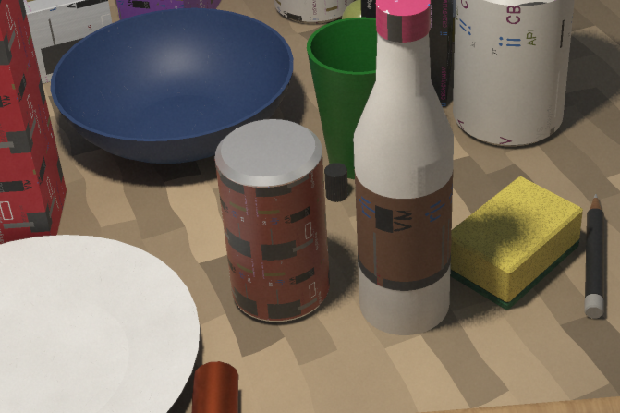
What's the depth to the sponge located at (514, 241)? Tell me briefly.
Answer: It's roughly 74.3 cm from the lens.
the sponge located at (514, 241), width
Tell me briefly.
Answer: That'd be about 6.3 cm.
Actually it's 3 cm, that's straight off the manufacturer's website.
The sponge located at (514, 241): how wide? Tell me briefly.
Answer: It's 3 cm, as stated.
